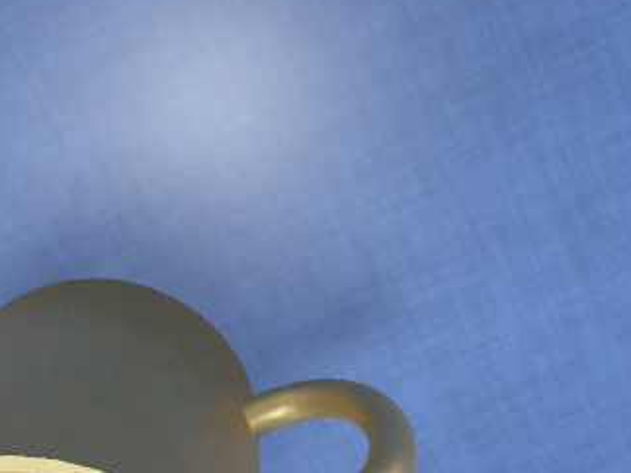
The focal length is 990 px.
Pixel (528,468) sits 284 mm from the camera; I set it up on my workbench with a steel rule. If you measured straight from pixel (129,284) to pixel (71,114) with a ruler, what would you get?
~47 mm
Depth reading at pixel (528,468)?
284 mm
